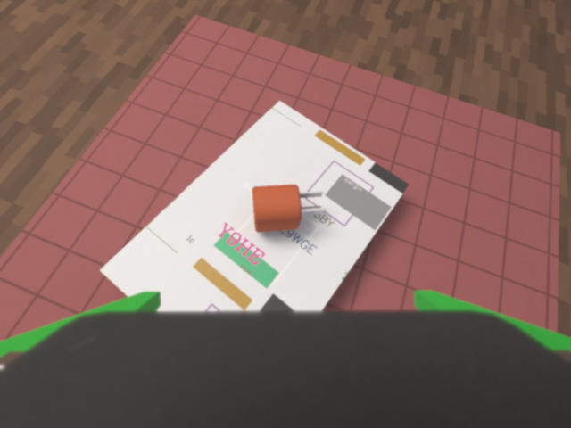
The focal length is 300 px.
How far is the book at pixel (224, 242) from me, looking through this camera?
21cm

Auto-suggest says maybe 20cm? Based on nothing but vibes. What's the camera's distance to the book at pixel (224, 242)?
21cm

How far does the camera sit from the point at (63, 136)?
27cm

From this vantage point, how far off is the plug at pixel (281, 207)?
19cm

